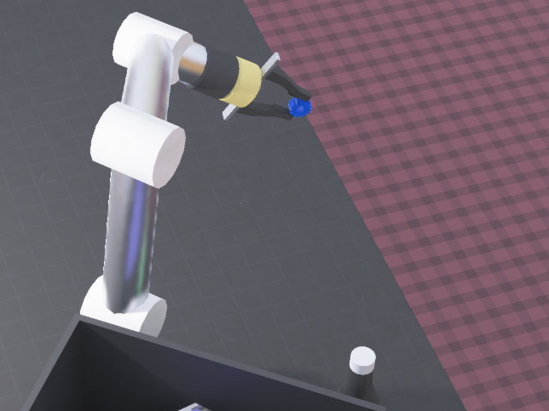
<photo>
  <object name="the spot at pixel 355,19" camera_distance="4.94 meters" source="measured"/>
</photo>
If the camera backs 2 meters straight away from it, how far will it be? 6.94 meters.
